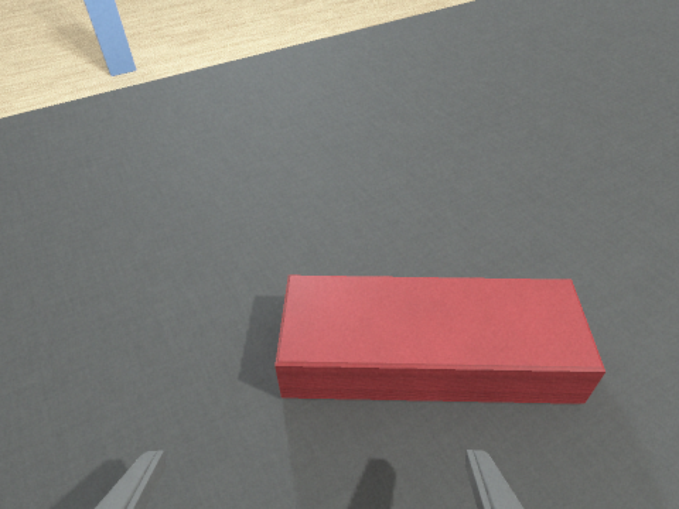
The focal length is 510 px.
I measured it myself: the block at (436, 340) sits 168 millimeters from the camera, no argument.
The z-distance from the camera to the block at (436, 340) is 168 millimeters.
